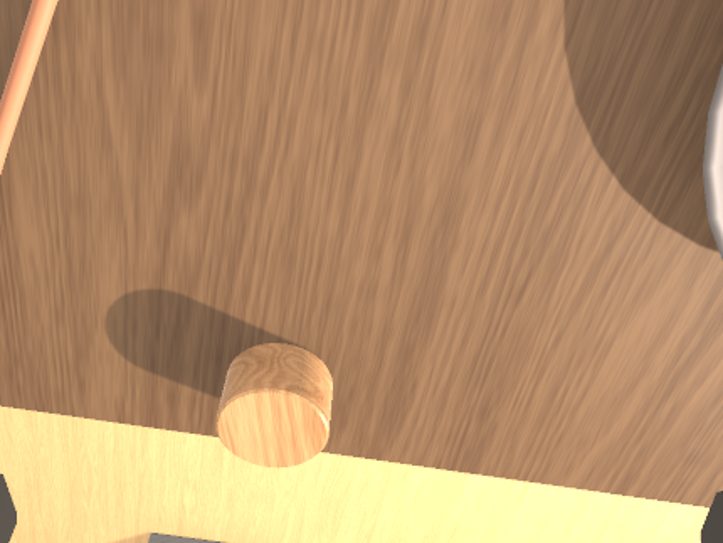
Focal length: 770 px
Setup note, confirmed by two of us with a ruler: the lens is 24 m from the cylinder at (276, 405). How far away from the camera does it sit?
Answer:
24 m can't be right. It looks like about 24 centimetres.
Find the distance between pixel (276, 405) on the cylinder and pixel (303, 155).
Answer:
8 centimetres
